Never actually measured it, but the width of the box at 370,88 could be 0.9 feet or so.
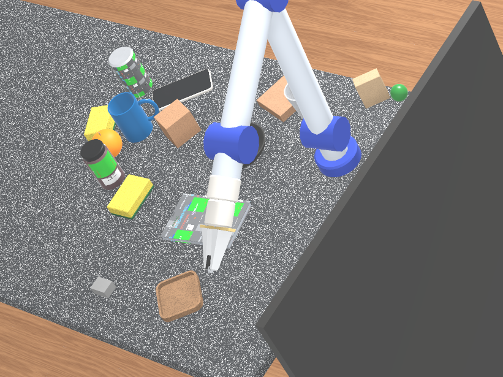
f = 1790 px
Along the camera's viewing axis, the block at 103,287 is 13 feet out.
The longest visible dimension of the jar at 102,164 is 0.4 feet.
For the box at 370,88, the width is 0.2 feet.
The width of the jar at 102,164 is 0.2 feet.
